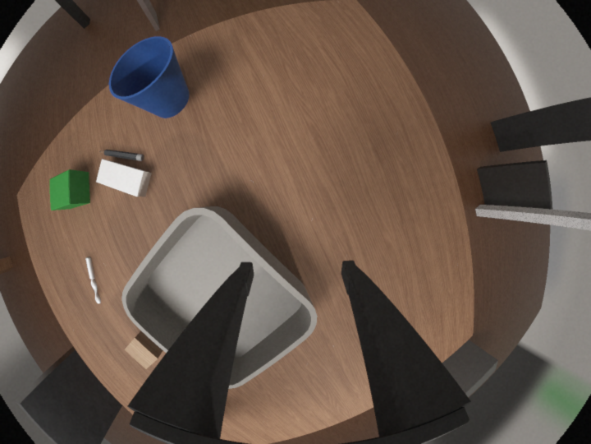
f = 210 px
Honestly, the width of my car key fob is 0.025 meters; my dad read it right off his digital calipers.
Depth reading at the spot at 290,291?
0.224 meters.
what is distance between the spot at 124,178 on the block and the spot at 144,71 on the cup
0.149 meters.
